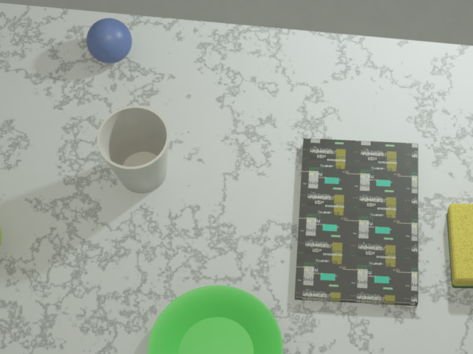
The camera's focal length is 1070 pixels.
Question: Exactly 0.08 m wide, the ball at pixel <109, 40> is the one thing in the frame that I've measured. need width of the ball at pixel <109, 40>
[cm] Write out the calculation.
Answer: Actual size = 8.0 cm (given)
There's nothing to calculate: the width is 8.0 cm.
